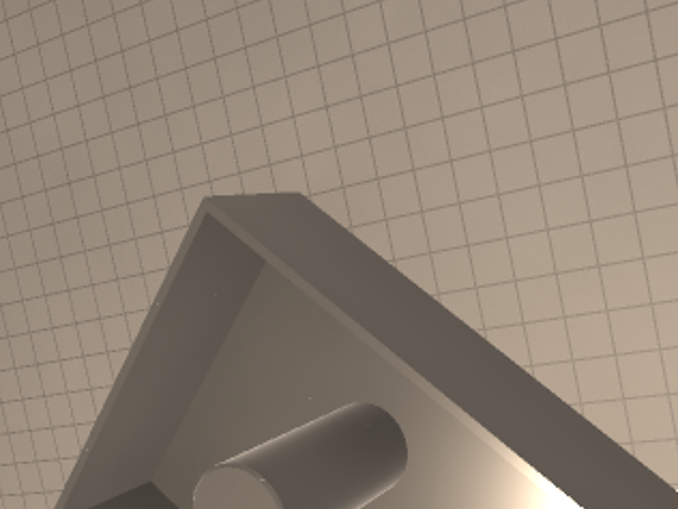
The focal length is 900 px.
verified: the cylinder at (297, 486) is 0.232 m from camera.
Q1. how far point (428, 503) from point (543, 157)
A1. It comes to 0.113 m.

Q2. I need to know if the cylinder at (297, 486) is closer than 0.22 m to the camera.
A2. No

